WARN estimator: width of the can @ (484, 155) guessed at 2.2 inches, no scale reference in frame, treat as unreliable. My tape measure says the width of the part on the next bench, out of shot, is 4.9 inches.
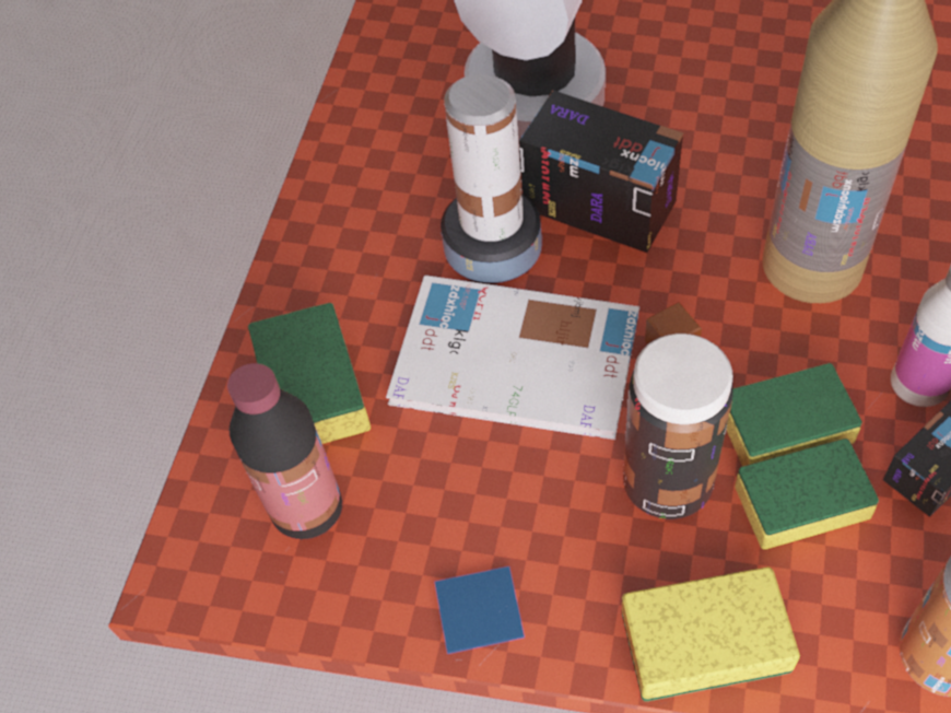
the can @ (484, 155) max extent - 5.3 inches.
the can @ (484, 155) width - 2 inches.
